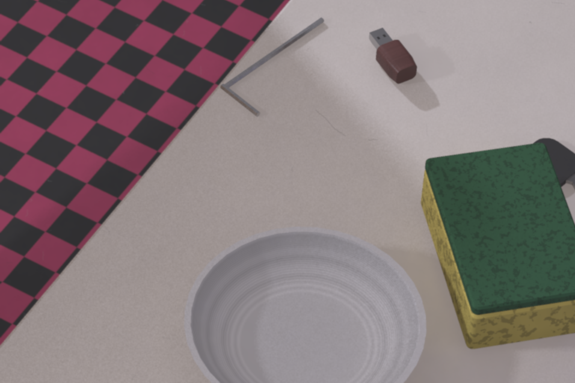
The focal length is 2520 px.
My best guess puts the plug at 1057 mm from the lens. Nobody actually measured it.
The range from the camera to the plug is 1283 mm.
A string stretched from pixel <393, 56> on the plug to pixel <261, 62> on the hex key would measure 67 mm.
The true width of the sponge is 66 mm.
